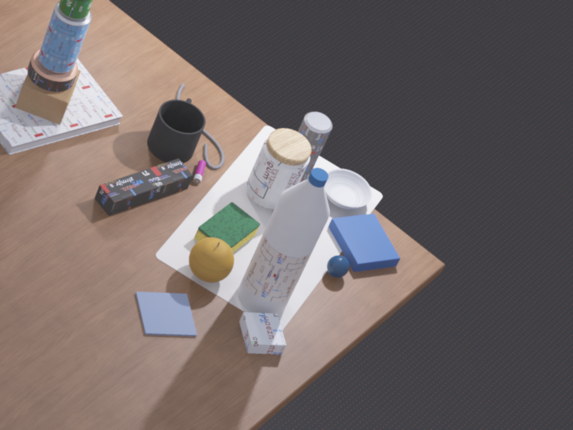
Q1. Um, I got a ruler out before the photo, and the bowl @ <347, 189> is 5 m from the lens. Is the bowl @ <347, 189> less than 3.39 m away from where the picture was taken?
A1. No.

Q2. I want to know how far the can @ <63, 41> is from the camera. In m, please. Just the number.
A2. 4.71

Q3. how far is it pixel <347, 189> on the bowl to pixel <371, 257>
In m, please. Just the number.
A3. 0.21

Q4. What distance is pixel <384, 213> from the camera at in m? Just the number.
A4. 6.36

